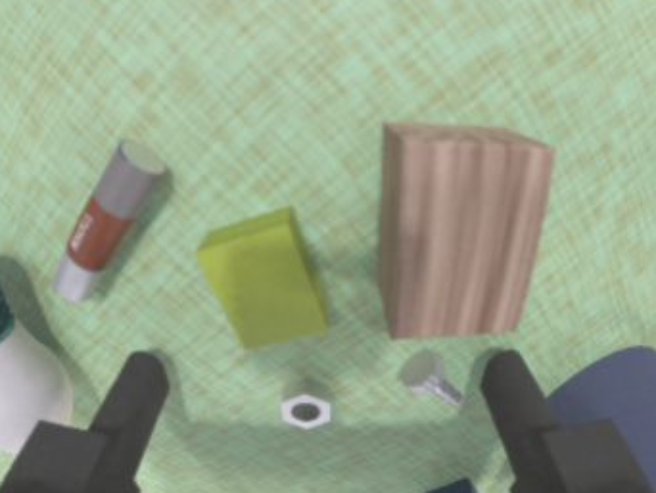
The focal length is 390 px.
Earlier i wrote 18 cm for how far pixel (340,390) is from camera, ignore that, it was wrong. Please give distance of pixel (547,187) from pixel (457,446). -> 12.6 cm
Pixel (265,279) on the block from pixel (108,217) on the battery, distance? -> 4.3 cm
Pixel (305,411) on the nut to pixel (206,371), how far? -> 3.8 cm
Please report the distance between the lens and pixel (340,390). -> 13.1 cm
